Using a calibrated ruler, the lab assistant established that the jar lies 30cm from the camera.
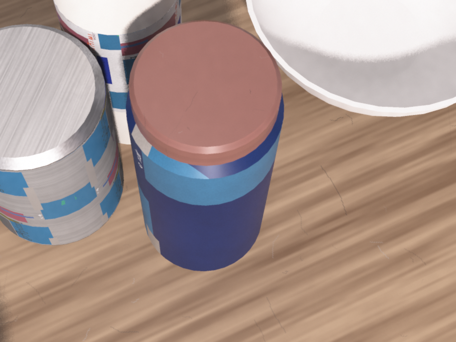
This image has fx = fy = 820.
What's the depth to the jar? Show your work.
Distance from the camera = 30.0 cm (given)
So the depth is 30.0 cm.
